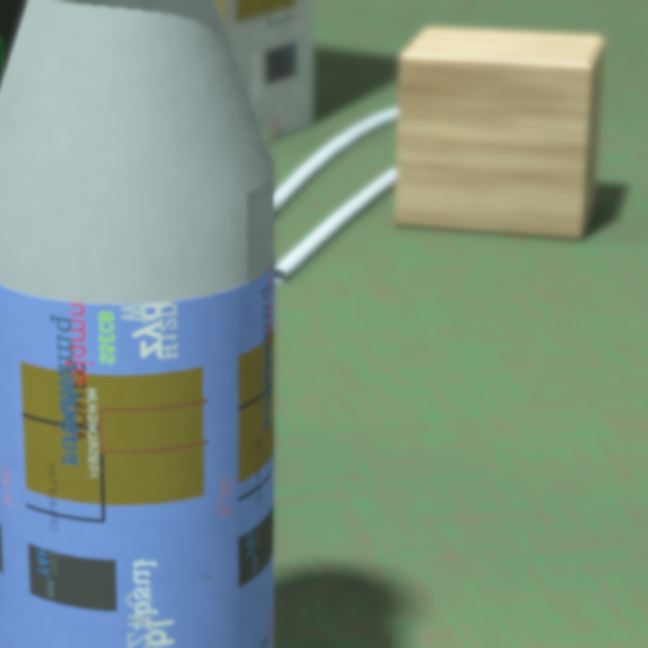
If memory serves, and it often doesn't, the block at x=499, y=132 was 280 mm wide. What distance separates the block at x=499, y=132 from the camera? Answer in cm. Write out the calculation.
Actual size ~ 6.2 cm
Endpoints: (398, 126), (597, 139)
Size in pixels = sqrt((597 - 398)**2 + (139 - 126)**2) = 199 px
Focal length ~ 1910 px
Depth = focal length * actual size / size in pixels = 1910 * 6.2 / 199 = 59.5 cm
